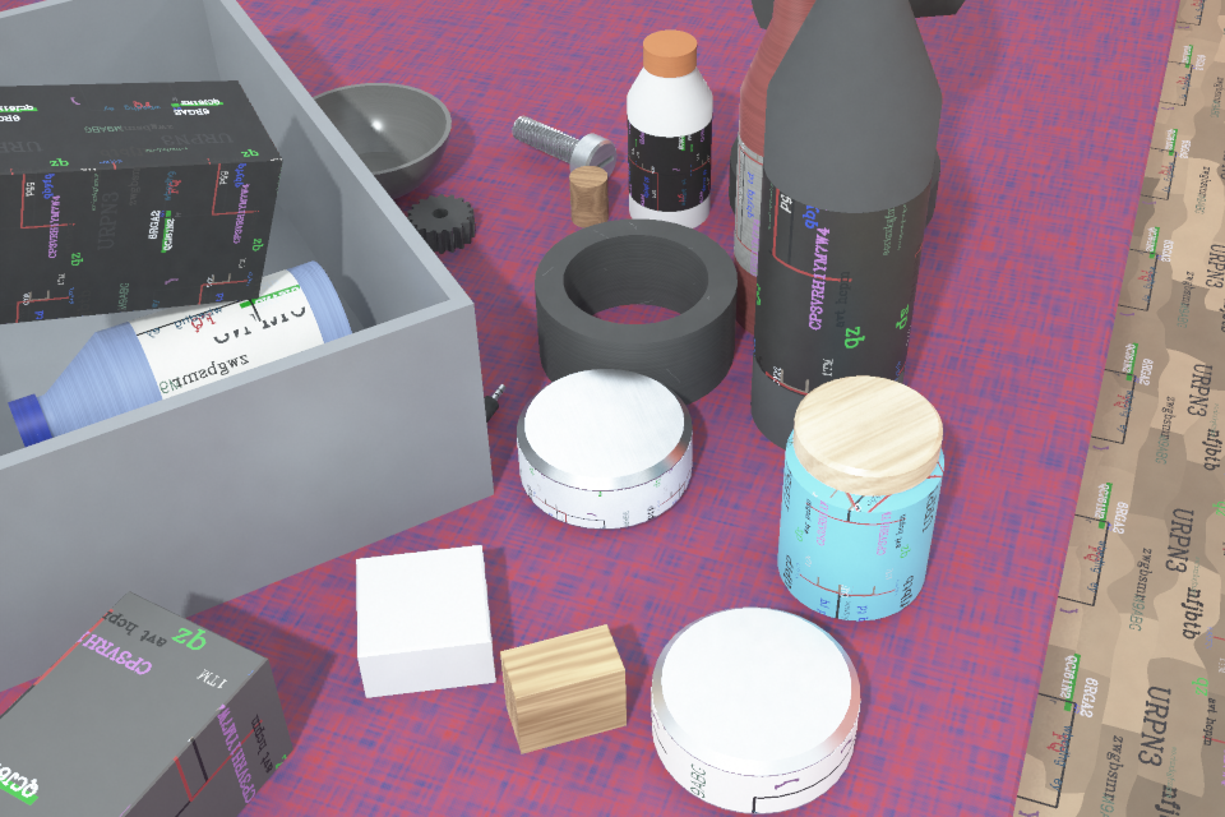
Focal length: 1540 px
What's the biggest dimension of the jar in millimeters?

I make the jar about 109 mm.

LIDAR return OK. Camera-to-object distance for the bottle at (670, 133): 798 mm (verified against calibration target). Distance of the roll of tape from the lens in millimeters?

That's 784 mm.

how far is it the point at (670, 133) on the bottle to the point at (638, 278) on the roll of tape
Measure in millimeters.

I get 79 mm.

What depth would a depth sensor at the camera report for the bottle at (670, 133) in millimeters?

The stated value is 798 mm.

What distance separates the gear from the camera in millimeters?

Depth: 828 mm.

